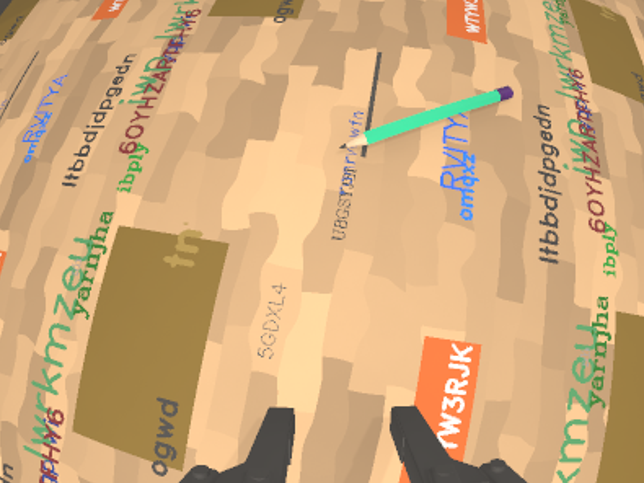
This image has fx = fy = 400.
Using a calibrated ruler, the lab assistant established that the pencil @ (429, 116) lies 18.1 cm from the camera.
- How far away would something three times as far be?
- 54.3 cm
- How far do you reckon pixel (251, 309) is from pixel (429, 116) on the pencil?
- 11.9 cm
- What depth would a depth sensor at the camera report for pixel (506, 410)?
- 14.4 cm
